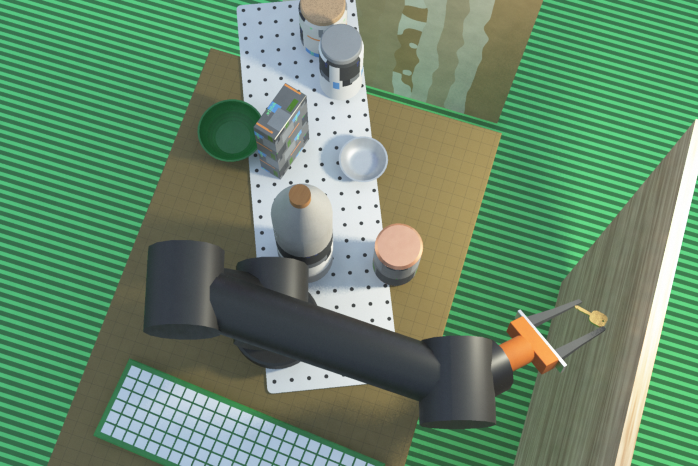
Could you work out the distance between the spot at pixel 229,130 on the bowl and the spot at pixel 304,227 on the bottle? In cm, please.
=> 38
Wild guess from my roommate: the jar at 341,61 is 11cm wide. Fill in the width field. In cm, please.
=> 7
